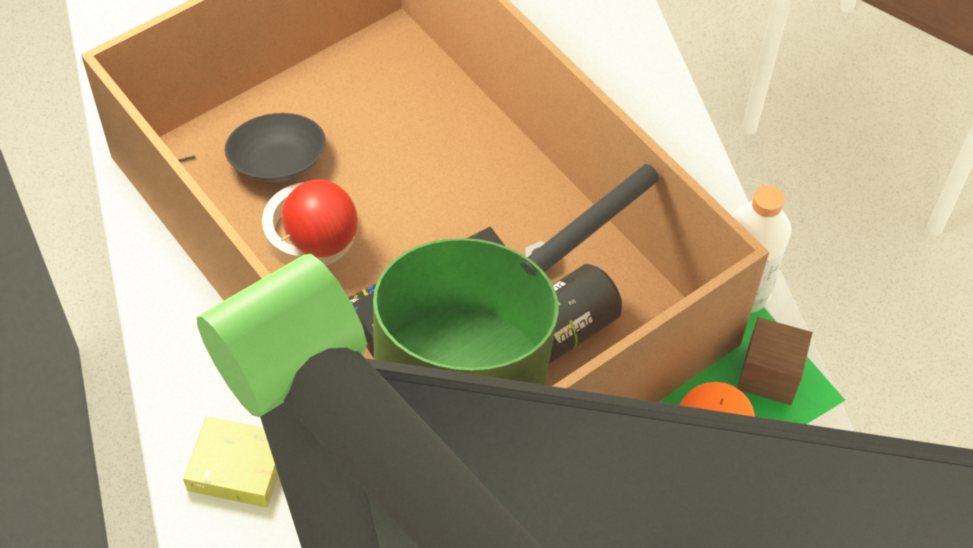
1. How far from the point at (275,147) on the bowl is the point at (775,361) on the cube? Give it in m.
0.6
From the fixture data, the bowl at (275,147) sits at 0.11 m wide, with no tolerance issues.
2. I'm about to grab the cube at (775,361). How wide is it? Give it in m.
0.06
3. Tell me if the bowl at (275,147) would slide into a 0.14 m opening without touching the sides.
Yes
